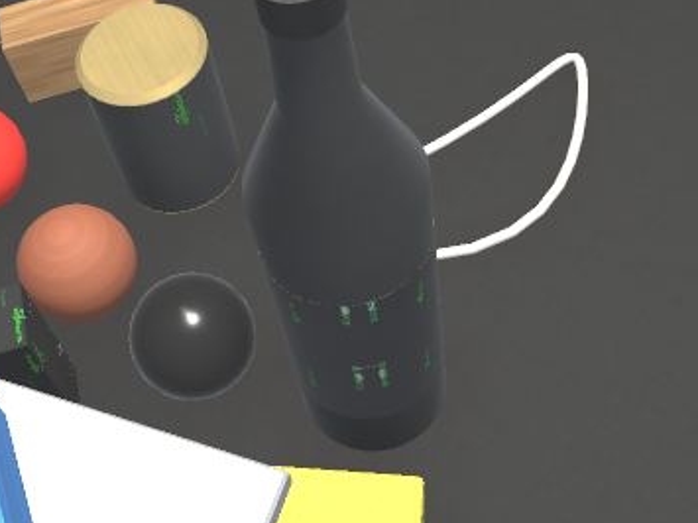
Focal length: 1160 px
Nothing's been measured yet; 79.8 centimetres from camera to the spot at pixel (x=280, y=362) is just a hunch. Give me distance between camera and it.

63.3 centimetres

